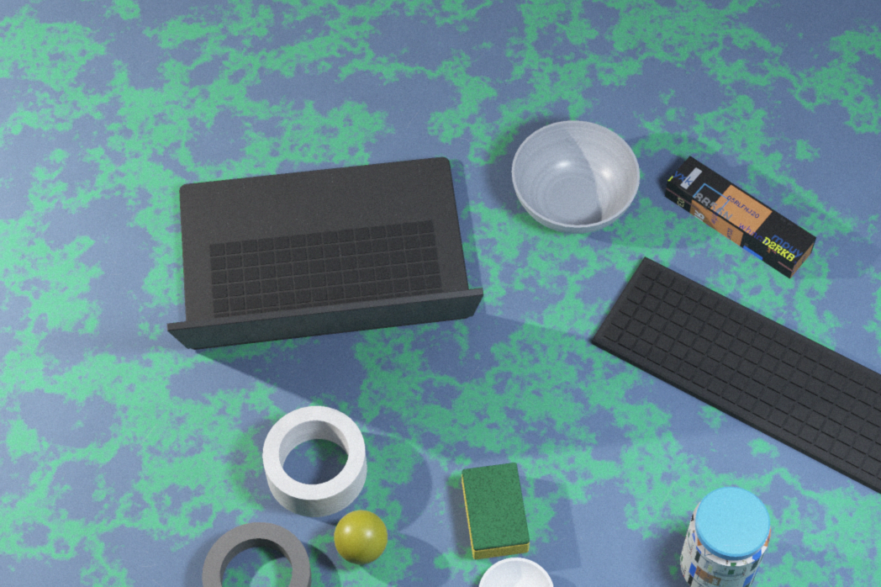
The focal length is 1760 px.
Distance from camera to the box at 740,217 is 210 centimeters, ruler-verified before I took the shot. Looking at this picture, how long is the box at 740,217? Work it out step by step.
Depth = 210.0 cm (your figure)
Endpoints: (674, 173), (805, 259)
Apparent span = √((805 − 674)² + (259 − 173)²) = 157 px
Physical span = depth × apparent span ÷ focal length = 210.0 × 157 ÷ 1760 = 18.7 cm
